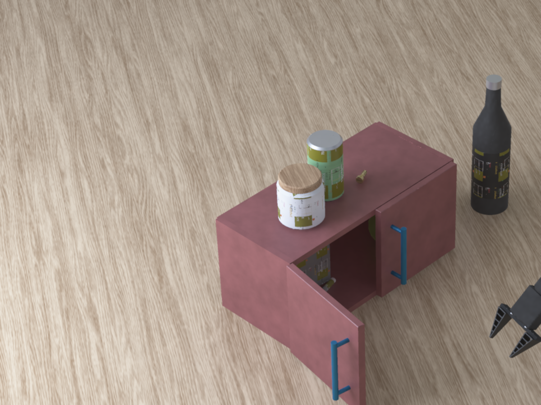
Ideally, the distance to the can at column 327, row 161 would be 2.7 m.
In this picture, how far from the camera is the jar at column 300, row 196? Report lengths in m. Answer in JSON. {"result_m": 3.07}
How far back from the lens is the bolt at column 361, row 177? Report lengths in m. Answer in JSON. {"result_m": 3.22}
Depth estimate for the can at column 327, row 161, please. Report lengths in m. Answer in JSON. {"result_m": 3.13}
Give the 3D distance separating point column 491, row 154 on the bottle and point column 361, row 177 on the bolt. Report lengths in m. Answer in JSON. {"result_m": 0.31}
